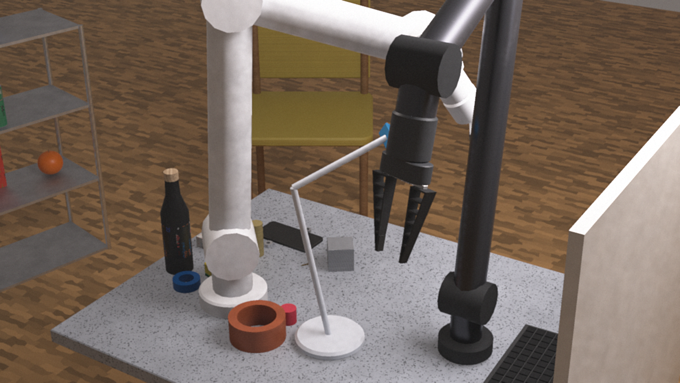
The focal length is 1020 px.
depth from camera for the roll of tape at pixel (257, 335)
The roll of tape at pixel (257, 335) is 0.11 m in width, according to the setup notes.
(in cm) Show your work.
Real size ≈ 11.0 cm (given)
Opposite edges: (228, 327), (285, 325)
Size in pixels = √((285 - 228)² + (327 - 325)²) = 57 px
Depth = focal length × real size / size in pixels = 1020 × 11.0 / 57 = 196.8 cm
